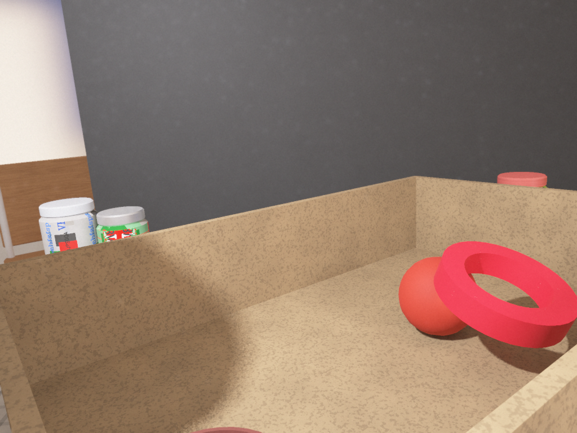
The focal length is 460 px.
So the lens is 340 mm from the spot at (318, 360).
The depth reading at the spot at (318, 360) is 340 mm.
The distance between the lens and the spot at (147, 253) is 372 mm.
